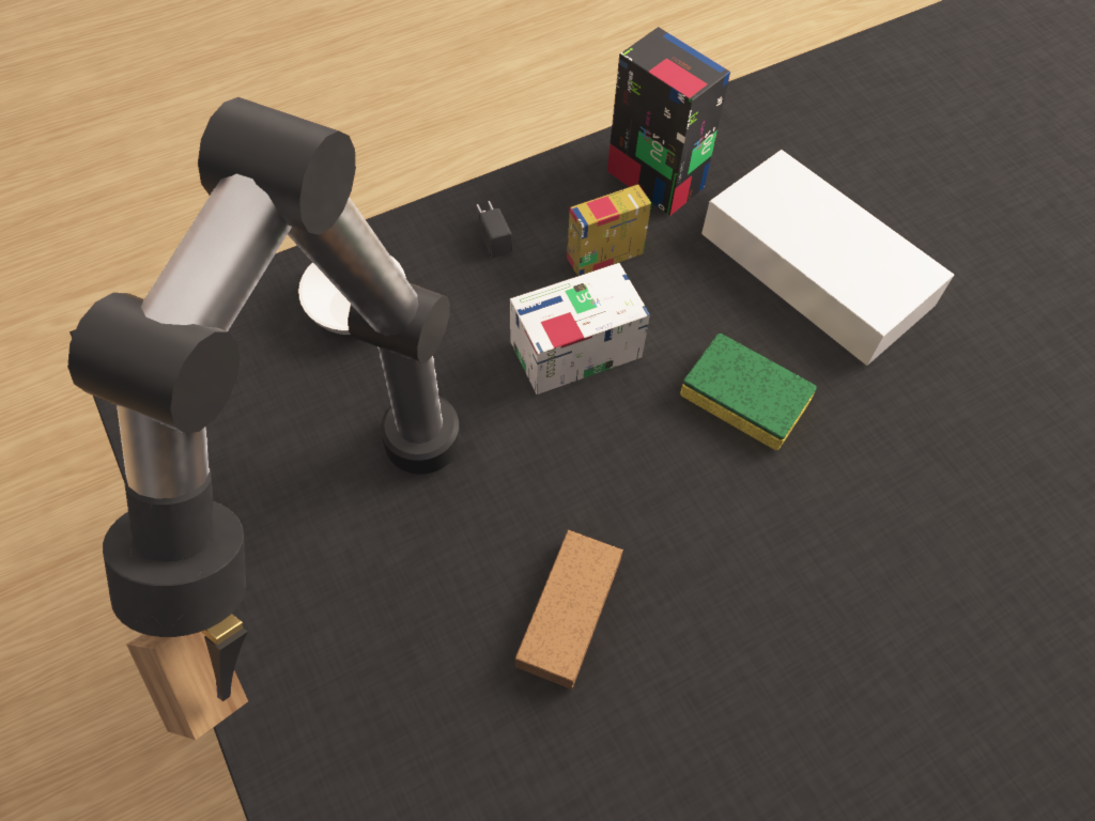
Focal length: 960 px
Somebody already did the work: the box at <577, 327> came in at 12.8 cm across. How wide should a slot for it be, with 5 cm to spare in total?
17.8 cm

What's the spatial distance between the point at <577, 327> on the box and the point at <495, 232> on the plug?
Around 17 cm

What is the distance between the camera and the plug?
Around 97.7 cm

